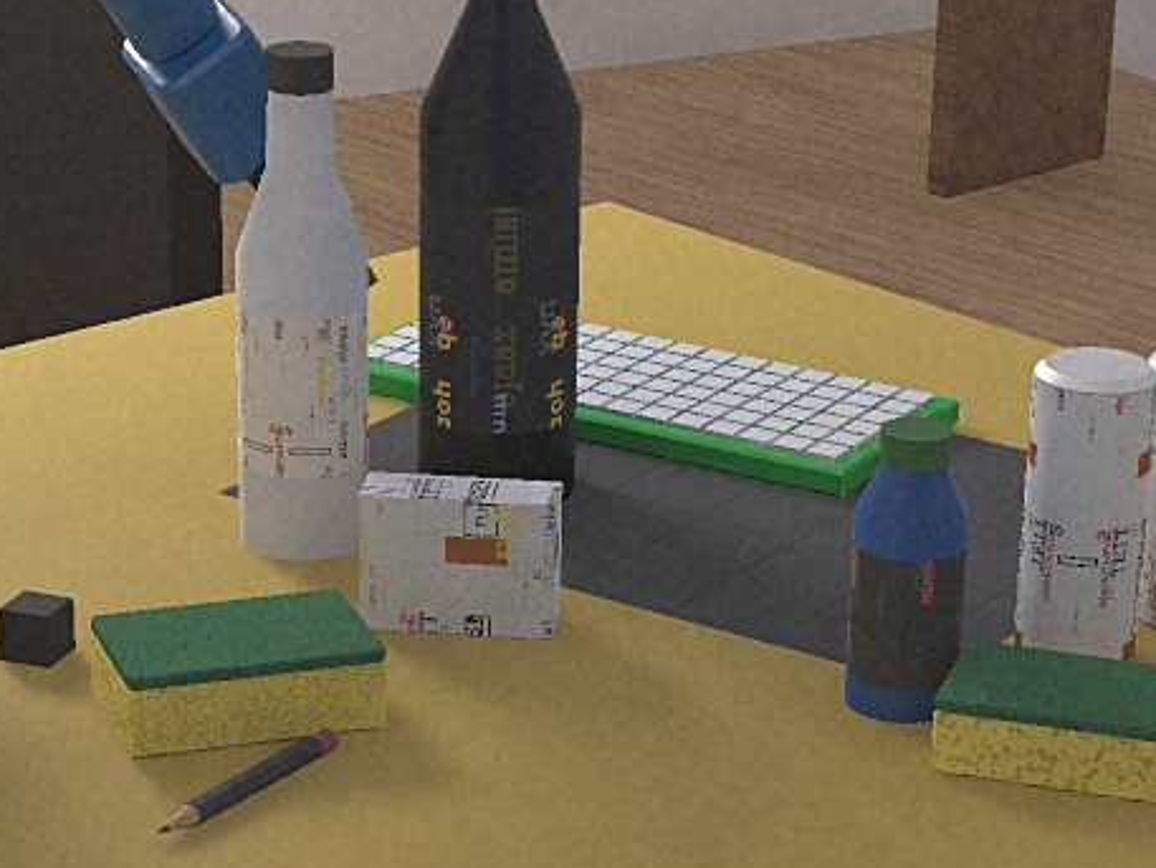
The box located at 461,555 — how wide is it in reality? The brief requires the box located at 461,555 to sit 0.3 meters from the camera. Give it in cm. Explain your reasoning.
Distance ~ 164.6 cm
Endpoints: (359, 550), (559, 561)
Size in the image = sqrt((559 - 359)**2 + (561 - 550)**2) = 200 px
Focal length ~ 3780 px
Physical size = distance * size in the image / focal length = 164.6 * 200 / 3780 = 8.7 cm
